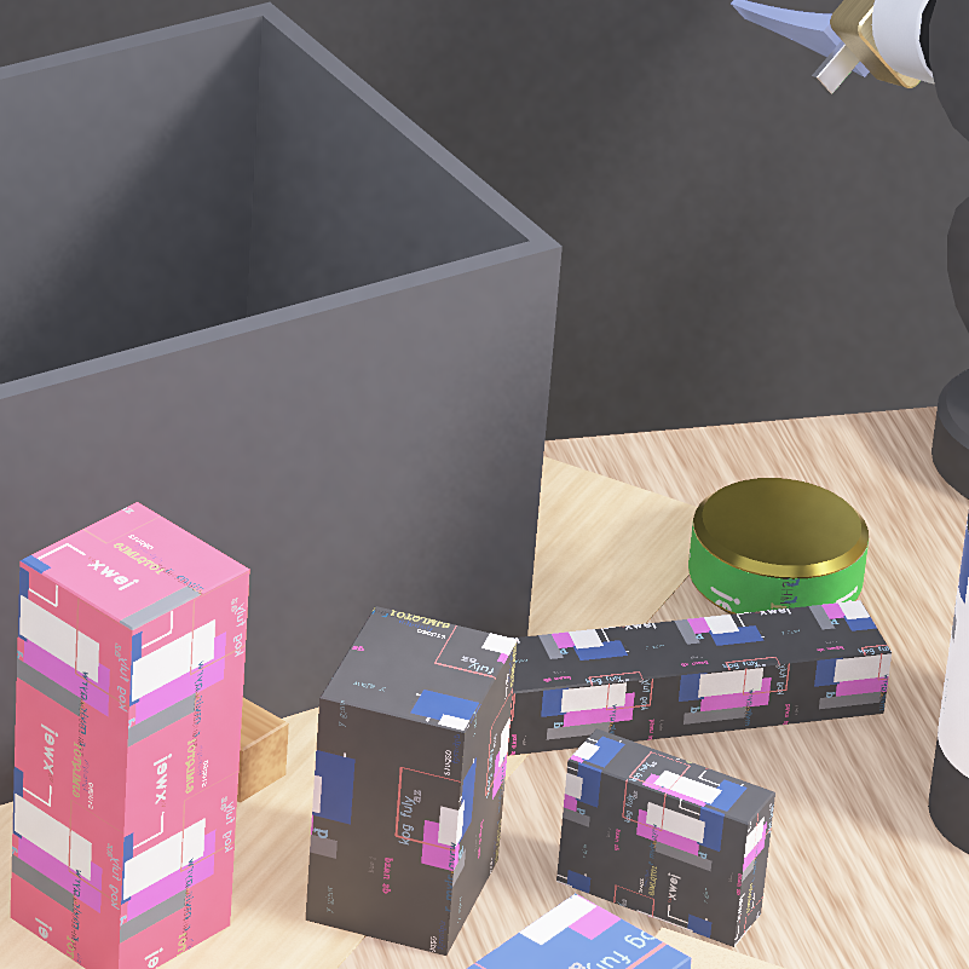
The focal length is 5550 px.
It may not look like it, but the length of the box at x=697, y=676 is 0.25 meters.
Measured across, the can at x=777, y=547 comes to 0.12 meters.
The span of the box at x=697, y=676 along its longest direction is 0.25 meters.
